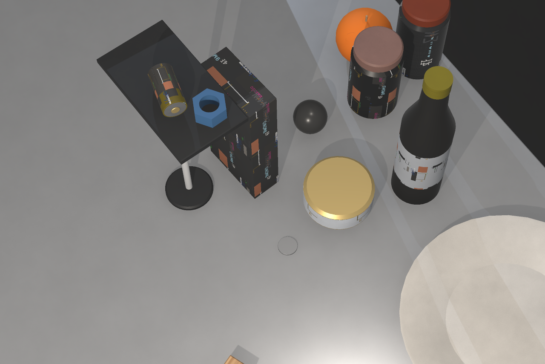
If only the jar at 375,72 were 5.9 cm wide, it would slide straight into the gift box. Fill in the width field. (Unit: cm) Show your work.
Distance ≈ 128.3 cm
Edge pixels: (349, 69), (401, 75)
Apparent span = √((401 - 349)² + (75 - 69)²) = 52 px
Focal length ≈ 1080 px
True span = distance × apparent span / focal length = 128.3 × 52 / 1080 = 6.2 cm
